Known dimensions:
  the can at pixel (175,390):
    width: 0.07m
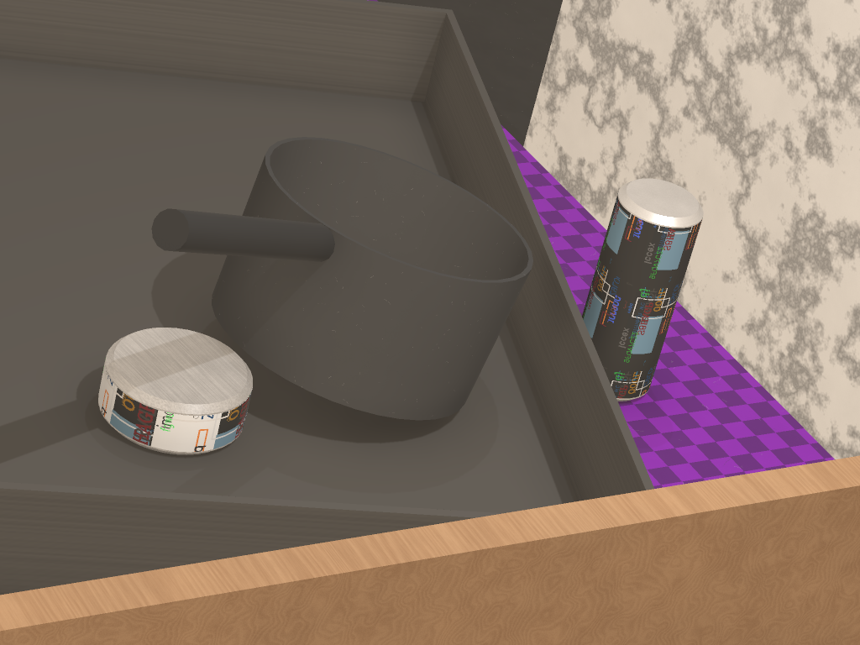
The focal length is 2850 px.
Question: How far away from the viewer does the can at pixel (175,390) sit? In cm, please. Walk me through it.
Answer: Physical span = 7.0 cm (given)
Edges: (102, 376), (247, 405)
Apparent span = √((247 - 102)² + (405 - 376)²) = 148 px
Depth = focal length × physical span / apparent span = 2850 × 7.0 / 148 = 134.8 cm
